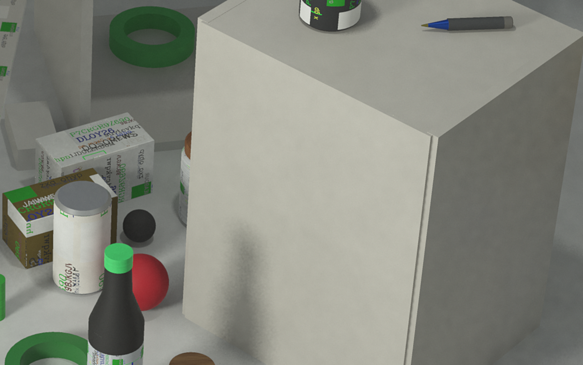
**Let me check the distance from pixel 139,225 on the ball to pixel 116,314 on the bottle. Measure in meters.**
0.36 m

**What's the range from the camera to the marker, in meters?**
2.77 m

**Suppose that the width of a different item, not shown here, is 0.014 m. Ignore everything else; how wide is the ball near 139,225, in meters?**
0.04 m

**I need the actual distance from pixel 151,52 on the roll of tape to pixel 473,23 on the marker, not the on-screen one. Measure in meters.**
0.71 m

